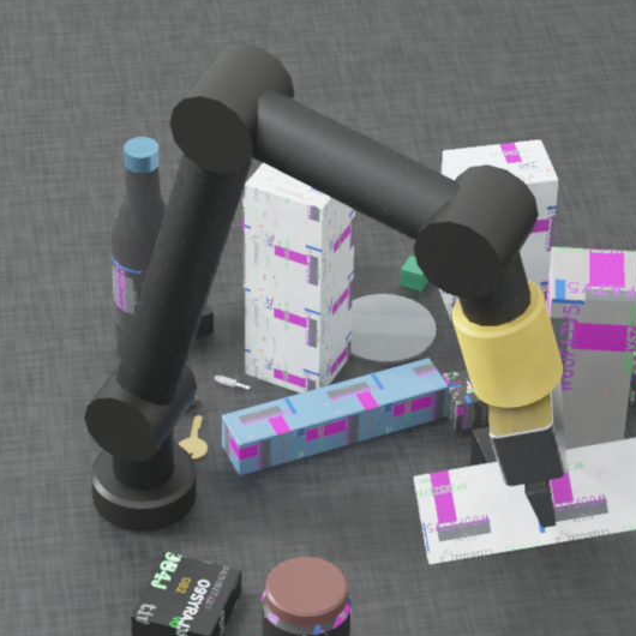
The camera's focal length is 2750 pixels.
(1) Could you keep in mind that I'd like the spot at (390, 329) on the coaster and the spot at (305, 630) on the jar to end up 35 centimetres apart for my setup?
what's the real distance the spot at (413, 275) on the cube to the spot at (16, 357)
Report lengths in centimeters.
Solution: 38 centimetres
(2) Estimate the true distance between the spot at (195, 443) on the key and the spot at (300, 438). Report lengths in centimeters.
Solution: 10 centimetres
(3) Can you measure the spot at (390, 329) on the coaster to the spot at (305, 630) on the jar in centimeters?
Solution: 47 centimetres
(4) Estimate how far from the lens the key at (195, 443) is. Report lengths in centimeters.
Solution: 244 centimetres
